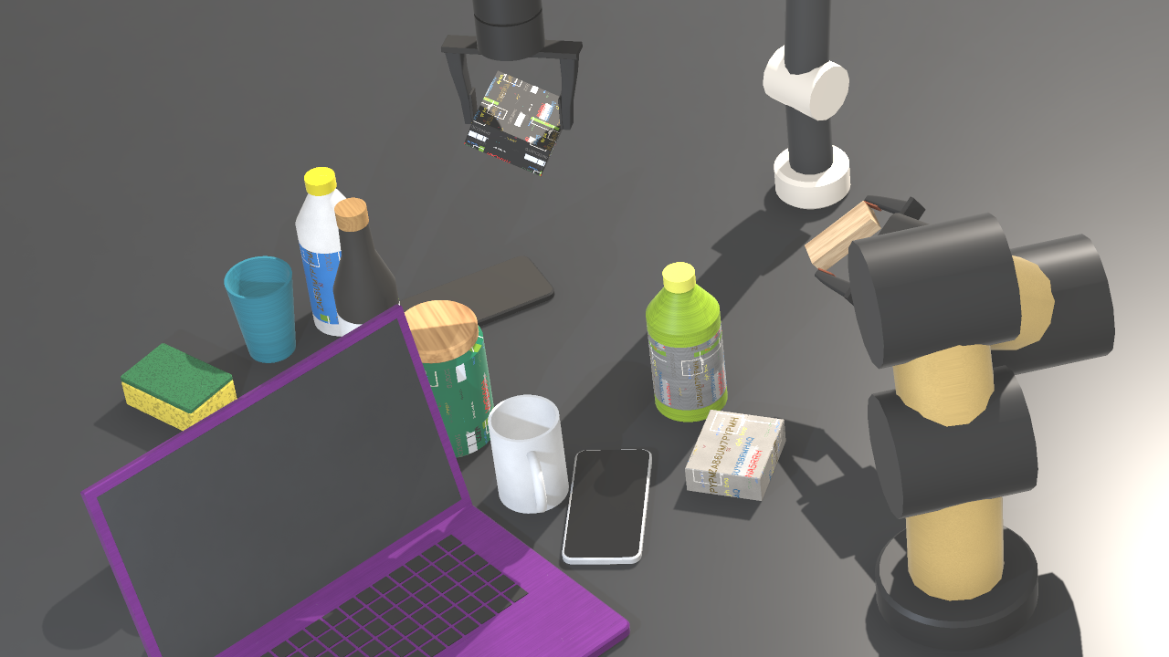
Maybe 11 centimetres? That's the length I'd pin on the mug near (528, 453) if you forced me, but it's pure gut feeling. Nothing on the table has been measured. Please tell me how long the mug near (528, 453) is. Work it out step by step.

Distance ≈ 299.8 cm
Opposite edges: (520, 395), (536, 511)
Apparent size = √((536 − 520)² + (511 − 395)²) = 117 px
Focal length ≈ 3260 px
Real size = distance × apparent size ÷ focal length = 299.8 × 117 ÷ 3260 = 10.8 cm
